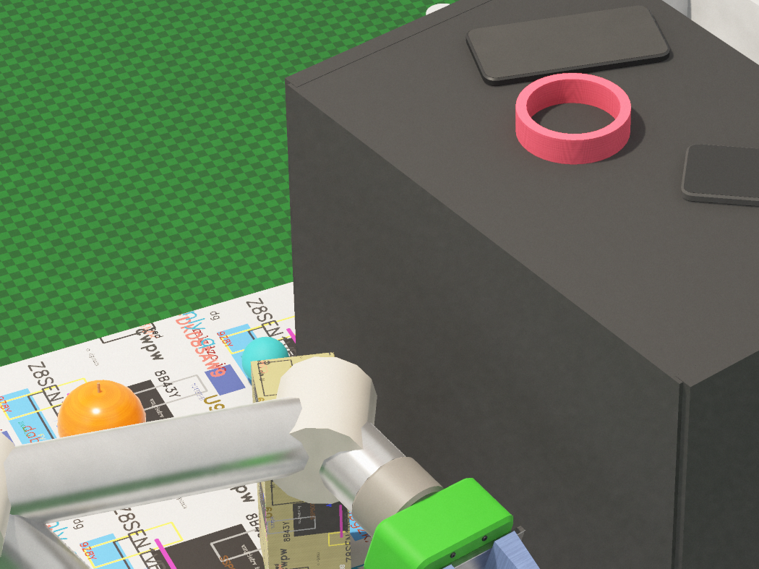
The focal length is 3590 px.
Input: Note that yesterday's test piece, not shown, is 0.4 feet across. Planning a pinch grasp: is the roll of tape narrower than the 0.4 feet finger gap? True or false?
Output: true
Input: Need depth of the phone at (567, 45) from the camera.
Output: 9.8 feet
